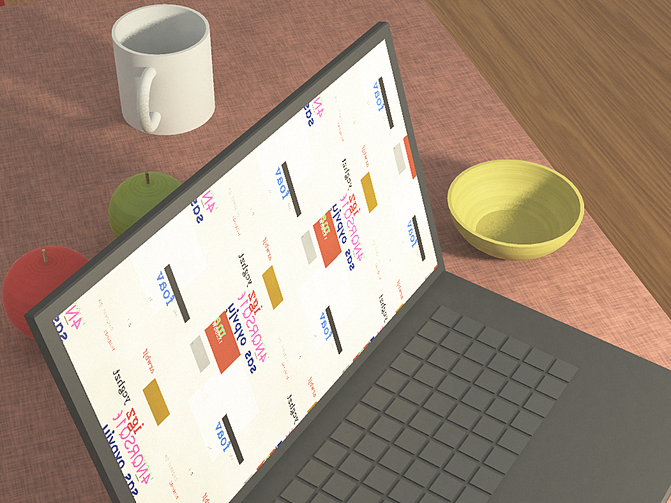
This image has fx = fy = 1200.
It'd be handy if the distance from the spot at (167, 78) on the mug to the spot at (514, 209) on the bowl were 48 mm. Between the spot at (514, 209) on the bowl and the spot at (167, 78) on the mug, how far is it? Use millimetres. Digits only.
313
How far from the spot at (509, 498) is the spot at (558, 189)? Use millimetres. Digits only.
301
